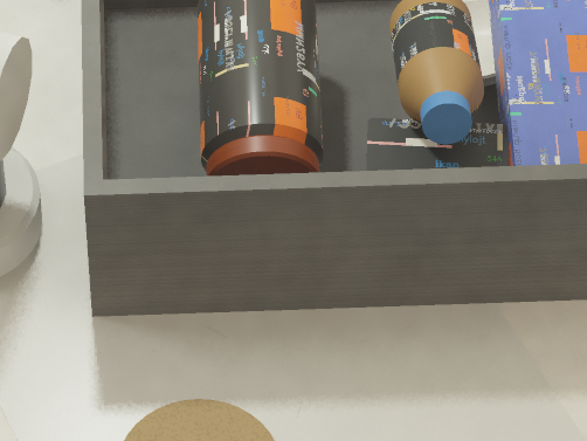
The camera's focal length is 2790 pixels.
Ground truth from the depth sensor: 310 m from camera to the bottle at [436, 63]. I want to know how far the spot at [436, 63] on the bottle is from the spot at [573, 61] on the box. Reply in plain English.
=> My estimate is 0.1 m.
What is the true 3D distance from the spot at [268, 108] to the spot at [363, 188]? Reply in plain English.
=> Estimated: 0.1 m.
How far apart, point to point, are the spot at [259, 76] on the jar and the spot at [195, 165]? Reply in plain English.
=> Around 0.1 m, point to point.
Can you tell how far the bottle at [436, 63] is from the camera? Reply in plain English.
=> 310 m can't be right. It looks like about 1.68 m.
